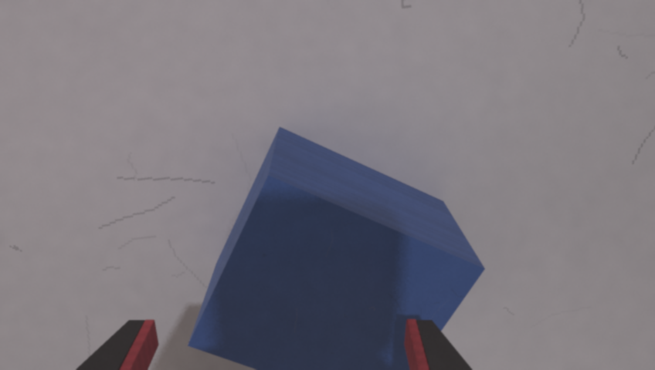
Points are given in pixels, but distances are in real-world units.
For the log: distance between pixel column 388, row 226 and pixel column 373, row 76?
Around 0.053 meters.

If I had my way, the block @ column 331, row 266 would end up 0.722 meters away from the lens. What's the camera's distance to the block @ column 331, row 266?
Estimated at 0.126 meters.

